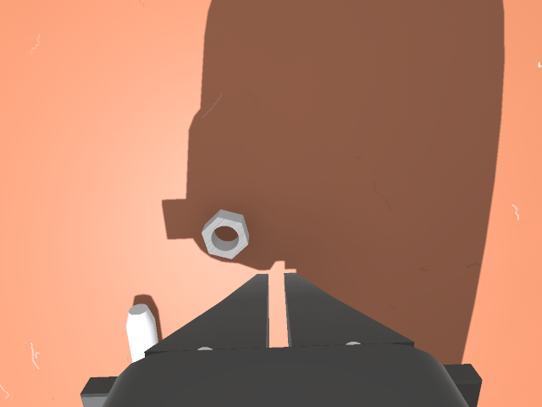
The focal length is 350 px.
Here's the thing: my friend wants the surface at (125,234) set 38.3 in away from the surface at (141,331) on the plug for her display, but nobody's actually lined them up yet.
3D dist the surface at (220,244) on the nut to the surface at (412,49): 3.9 in
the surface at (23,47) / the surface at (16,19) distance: 0.3 in
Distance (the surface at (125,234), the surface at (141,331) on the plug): 1.6 in
